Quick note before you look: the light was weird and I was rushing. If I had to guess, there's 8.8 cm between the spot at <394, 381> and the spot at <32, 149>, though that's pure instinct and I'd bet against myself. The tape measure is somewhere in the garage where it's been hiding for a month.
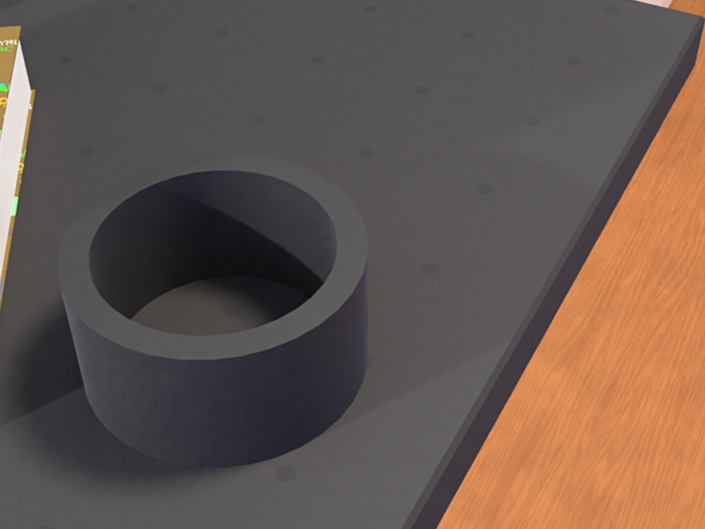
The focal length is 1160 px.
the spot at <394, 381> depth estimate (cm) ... 37.8
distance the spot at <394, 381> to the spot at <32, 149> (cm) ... 19.2
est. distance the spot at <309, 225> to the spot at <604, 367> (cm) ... 109.3
